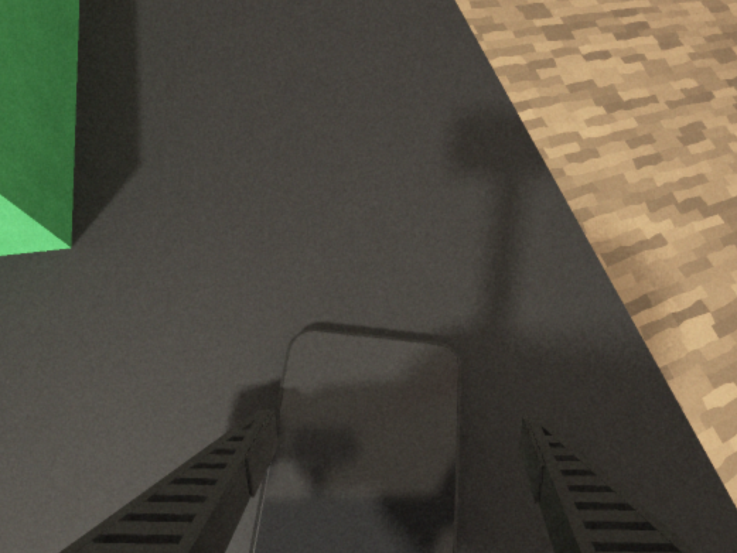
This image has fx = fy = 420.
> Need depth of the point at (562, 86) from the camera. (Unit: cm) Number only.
112.7
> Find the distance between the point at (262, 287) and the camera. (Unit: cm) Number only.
19.4
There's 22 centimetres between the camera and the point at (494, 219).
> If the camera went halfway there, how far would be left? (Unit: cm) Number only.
11
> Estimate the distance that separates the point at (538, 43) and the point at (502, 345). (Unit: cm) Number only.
131.4
